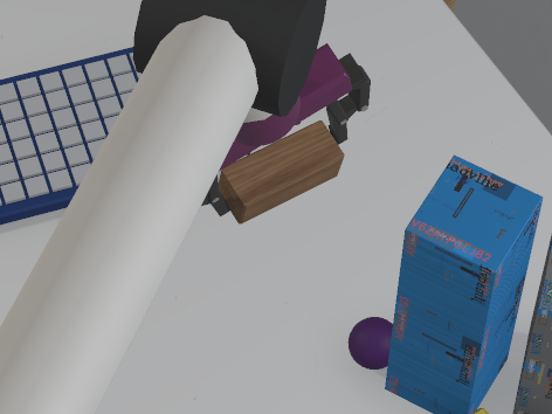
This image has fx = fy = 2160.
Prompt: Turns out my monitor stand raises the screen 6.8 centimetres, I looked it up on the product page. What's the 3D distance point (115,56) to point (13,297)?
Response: Around 23.4 centimetres.

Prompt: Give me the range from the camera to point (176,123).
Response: Maybe 103.4 centimetres.

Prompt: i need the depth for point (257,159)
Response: Looks like 133.8 centimetres.

